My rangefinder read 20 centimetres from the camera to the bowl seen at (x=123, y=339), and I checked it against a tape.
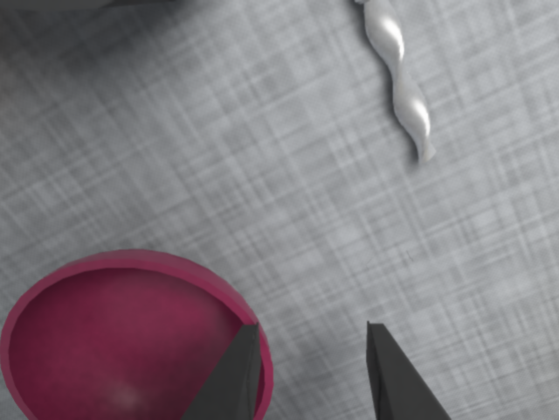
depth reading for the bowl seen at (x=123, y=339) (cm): 20
